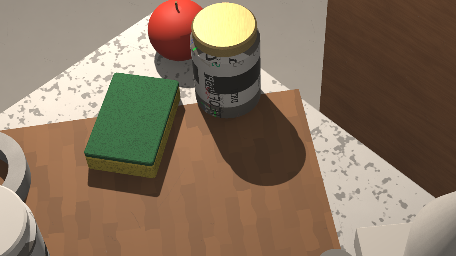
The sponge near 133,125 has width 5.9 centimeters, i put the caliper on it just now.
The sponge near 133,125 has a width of 5.9 centimeters.
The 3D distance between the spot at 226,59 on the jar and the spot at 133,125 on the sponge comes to 9.3 centimeters.
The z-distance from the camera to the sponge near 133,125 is 67.1 centimeters.
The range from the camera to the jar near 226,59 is 63.8 centimeters.
